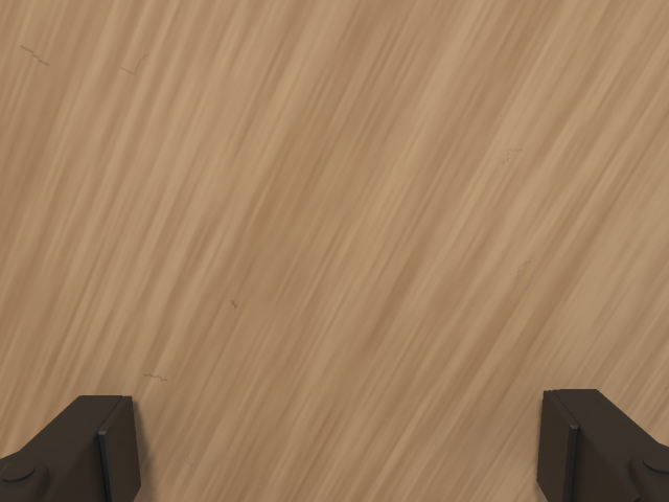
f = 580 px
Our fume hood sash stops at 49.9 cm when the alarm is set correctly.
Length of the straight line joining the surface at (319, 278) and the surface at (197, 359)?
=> It comes to 3 cm.
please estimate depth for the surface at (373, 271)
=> I'd say 11.5 cm.
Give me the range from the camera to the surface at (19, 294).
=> 11.5 cm or so.
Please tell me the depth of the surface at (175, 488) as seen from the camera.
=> Its depth is about 12.6 cm.
